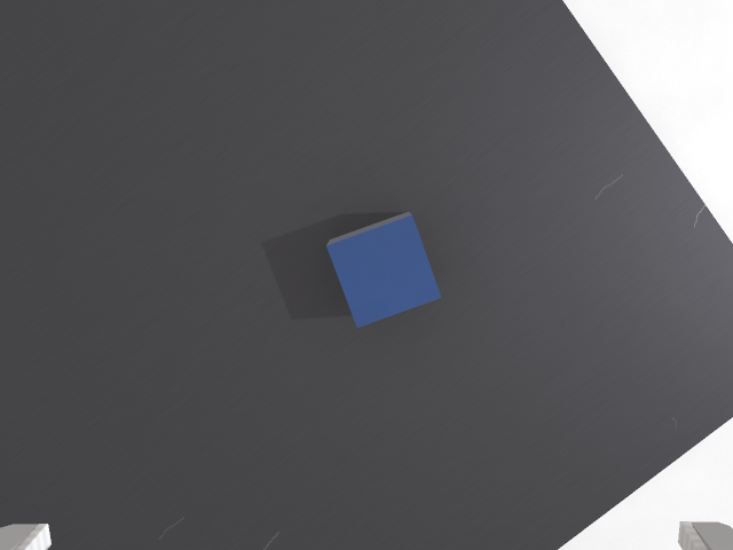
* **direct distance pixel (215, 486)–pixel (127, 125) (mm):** 155
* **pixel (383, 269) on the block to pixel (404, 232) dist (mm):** 17
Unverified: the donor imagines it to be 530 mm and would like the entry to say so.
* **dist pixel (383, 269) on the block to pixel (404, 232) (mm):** 17
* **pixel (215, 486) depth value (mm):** 305
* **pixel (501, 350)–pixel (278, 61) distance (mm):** 151
